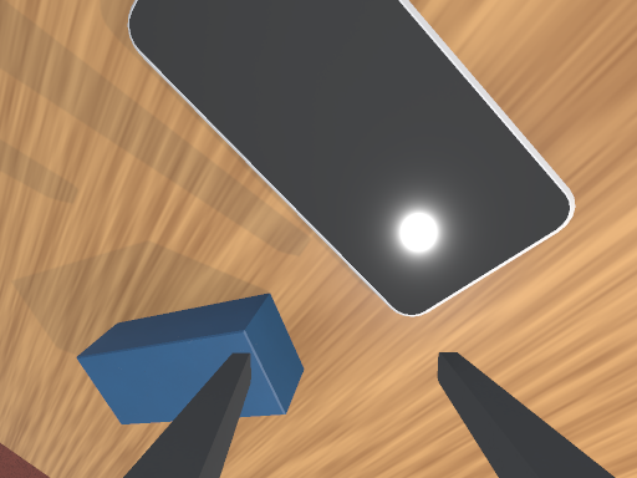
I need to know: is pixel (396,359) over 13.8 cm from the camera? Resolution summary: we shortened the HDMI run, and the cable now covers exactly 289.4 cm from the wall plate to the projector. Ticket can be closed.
yes
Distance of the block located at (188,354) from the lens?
16.3 cm
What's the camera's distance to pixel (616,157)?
11.9 cm
